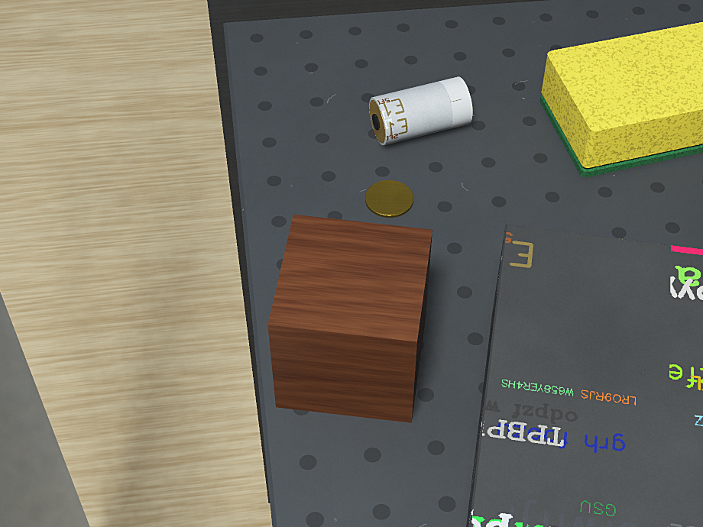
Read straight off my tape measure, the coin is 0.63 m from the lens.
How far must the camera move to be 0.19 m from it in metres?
0.44 m
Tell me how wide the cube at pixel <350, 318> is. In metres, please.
~0.064 m
